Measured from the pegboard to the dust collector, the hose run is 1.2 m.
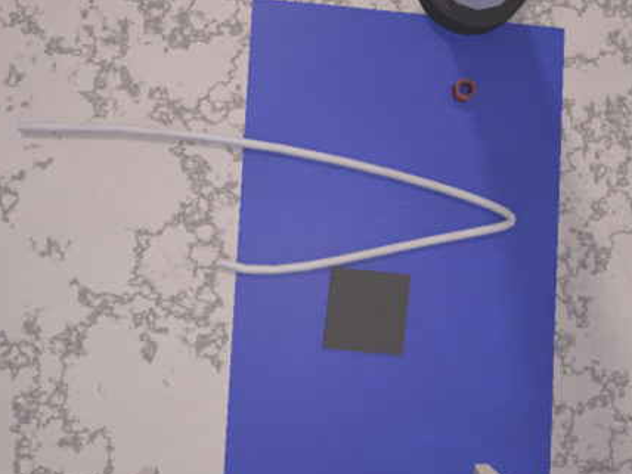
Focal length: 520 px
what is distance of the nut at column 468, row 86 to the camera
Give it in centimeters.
40.5 centimetres.
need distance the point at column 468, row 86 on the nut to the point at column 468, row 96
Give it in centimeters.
1.1 centimetres.
